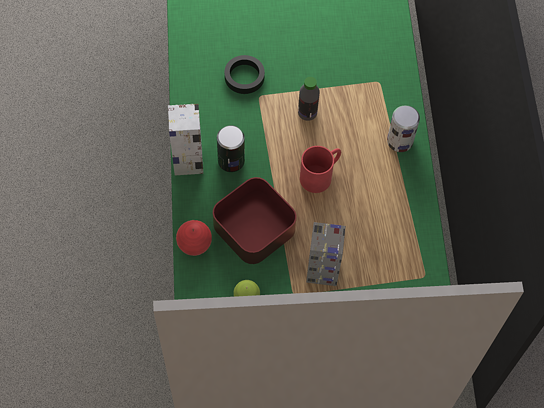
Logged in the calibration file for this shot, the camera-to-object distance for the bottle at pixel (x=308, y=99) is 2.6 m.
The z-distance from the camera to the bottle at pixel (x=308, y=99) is 2.6 m.
